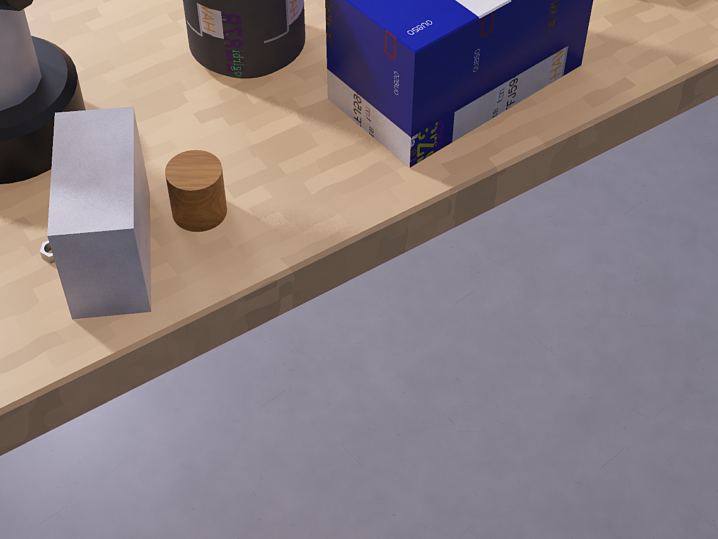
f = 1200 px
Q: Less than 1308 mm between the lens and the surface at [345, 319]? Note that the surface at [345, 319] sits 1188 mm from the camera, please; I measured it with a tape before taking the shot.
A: Yep
